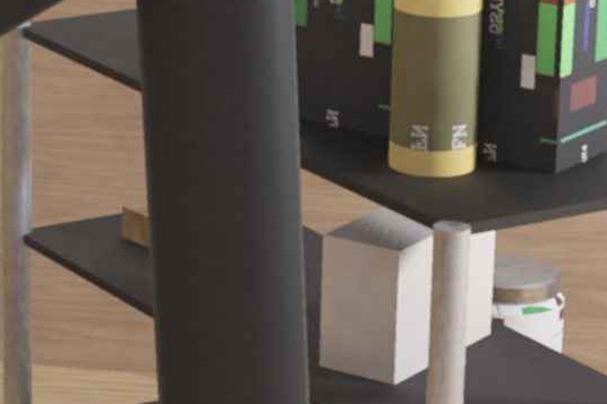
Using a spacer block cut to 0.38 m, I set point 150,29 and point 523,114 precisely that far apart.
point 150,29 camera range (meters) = 1.55
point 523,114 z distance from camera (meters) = 1.87
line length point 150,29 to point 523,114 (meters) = 0.38
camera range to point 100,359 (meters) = 2.69
